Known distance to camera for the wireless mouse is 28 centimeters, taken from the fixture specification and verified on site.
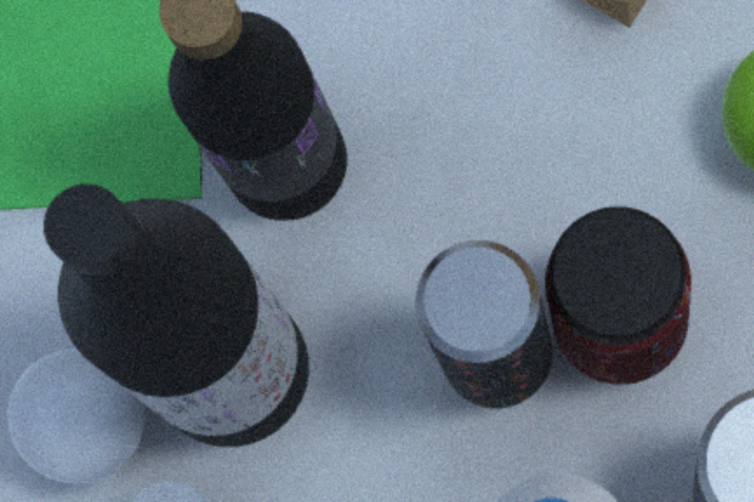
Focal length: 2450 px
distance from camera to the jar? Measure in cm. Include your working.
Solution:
Actual span ≈ 6.4 cm
Opposite edges: (547, 295), (690, 295)
Apparent span = 690 - 547 = 143 px
Distance = focal length × actual span / apparent span = 2450 × 6.4 / 143 = 109.7 cm
